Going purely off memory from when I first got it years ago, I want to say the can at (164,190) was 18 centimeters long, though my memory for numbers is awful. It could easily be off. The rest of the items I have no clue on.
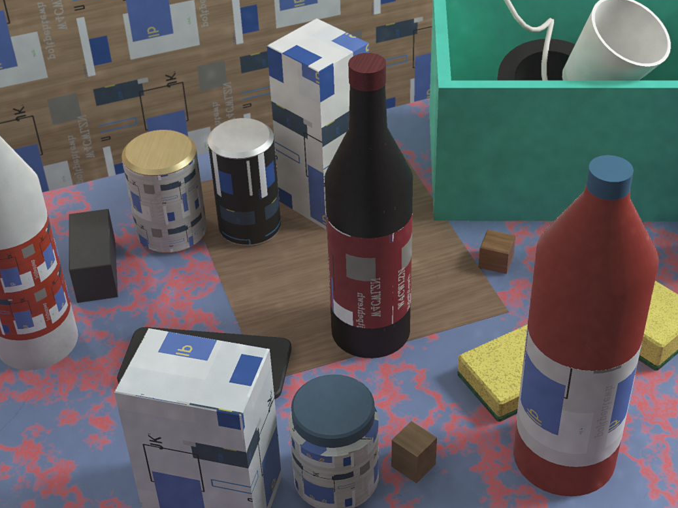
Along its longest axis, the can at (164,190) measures 13 centimeters.
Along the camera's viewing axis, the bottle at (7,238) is 95 centimeters out.
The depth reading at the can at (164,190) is 111 centimeters.
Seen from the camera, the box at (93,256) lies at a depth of 110 centimeters.
